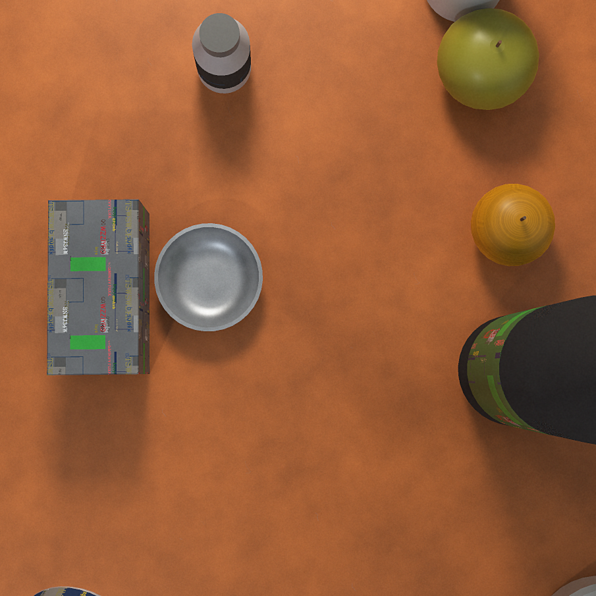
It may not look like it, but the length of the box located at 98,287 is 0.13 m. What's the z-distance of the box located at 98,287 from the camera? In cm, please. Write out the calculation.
Real size = 13.0 cm (as stated)
Opposite edges: (98, 199), (98, 374)
Size in pixels = 374 - 199 = 175 px
Focal length ≈ 1090 px
Distance = focal length · real size / size in pixels = 1090 · 13.0 / 175 = 81.0 cm
